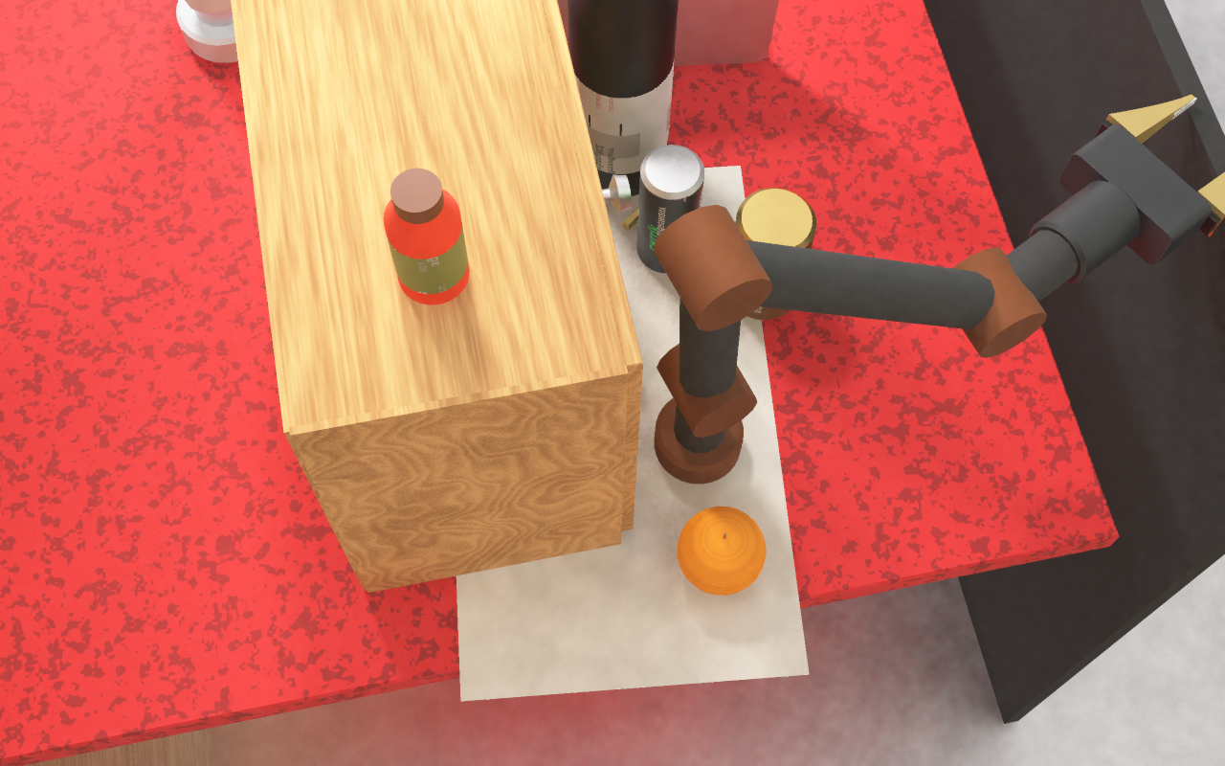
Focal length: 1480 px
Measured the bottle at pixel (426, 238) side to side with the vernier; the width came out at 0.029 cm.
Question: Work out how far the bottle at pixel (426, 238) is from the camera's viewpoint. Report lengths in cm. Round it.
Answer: 87 cm.

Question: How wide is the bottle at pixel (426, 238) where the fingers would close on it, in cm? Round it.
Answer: It looks closer to 4 cm, so I'd double-check that 0.029 cm.

